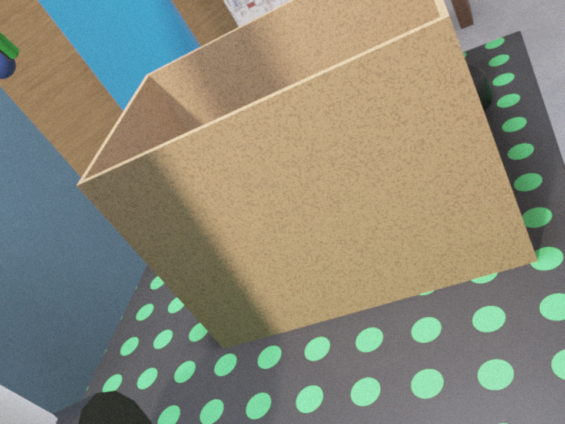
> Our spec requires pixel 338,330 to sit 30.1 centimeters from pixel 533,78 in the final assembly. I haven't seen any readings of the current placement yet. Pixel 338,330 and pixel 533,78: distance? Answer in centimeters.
~37.5 centimeters
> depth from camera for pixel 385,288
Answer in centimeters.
~48.6 centimeters
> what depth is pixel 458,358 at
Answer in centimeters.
~42.2 centimeters
